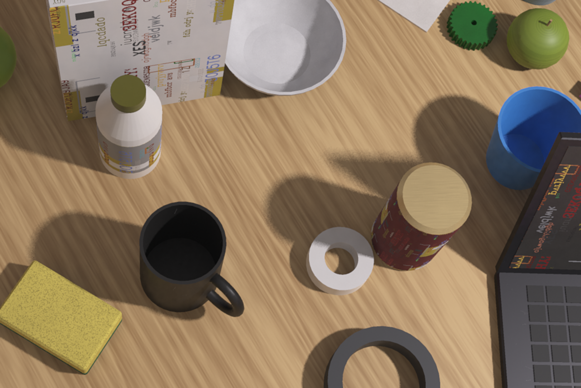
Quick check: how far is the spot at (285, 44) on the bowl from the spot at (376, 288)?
10.4 in.
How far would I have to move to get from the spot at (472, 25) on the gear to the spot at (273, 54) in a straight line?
8.3 in.
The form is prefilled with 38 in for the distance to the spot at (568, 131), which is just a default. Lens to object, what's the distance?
40.9 in.
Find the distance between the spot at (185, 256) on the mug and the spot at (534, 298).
13.1 in.
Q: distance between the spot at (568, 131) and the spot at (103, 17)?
18.1 in.
